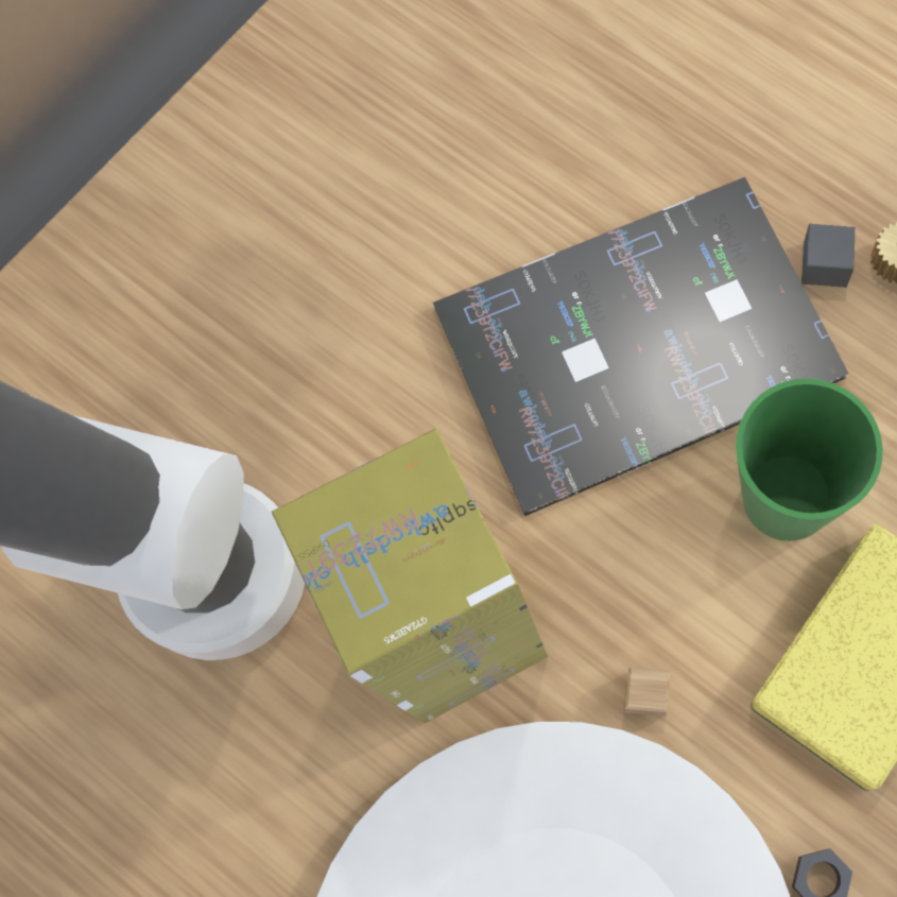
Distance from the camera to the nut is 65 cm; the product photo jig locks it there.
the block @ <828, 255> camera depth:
73.7 cm
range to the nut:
65 cm
